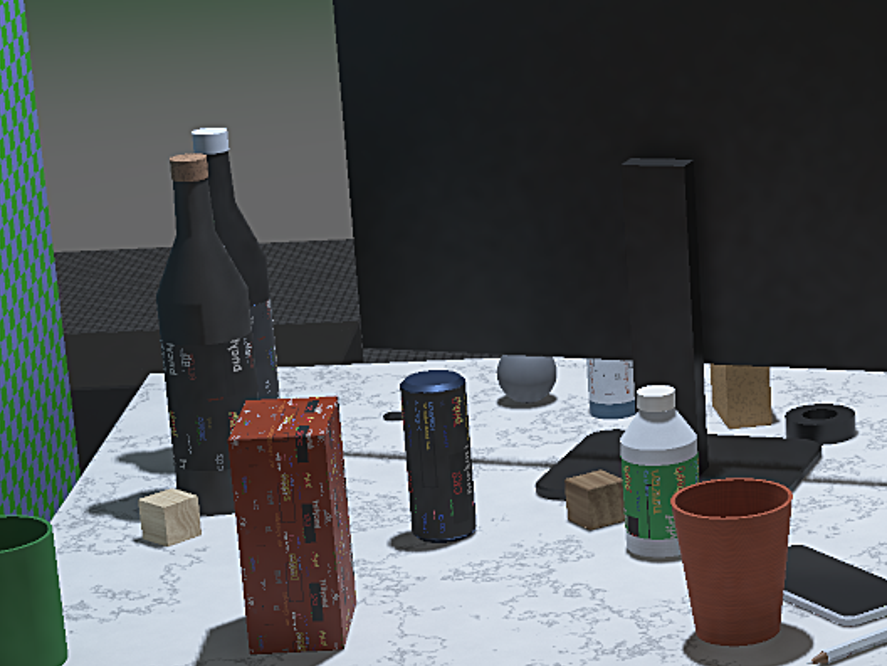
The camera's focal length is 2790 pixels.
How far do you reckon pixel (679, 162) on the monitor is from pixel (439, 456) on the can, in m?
Close to 0.32 metres.
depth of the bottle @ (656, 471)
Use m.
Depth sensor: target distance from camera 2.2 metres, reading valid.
It's 2.2 metres away.
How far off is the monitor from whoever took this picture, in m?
The camera is 2.31 metres from the monitor.
